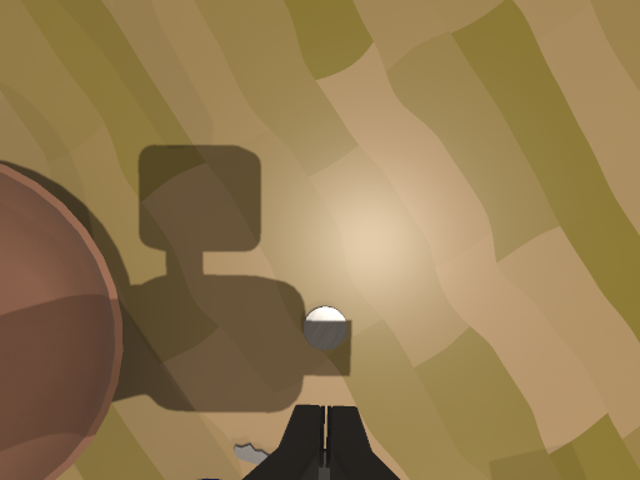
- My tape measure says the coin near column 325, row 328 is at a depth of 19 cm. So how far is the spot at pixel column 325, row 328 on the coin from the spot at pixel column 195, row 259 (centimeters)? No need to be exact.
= 6
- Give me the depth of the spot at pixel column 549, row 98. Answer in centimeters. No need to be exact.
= 19
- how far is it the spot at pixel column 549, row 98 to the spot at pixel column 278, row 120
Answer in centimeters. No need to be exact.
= 12
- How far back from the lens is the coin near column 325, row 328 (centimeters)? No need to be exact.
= 19
